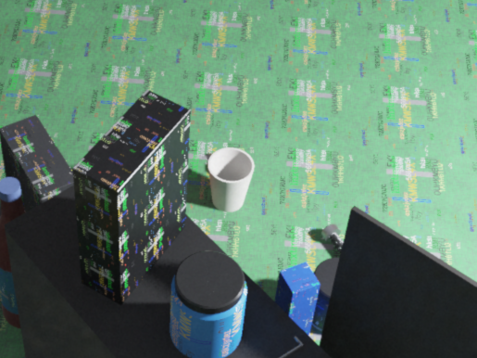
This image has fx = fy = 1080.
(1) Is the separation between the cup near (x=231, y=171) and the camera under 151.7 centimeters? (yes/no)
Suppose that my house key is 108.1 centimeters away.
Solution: no
